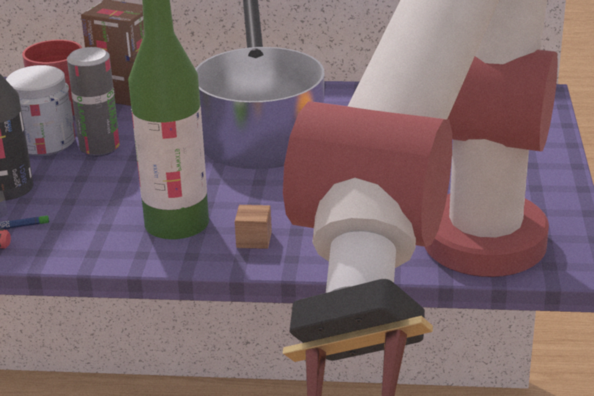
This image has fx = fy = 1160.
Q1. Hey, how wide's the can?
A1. 0.05 metres

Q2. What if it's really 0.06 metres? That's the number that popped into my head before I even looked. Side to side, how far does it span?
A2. 0.05 metres

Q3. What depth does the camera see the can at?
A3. 1.46 metres

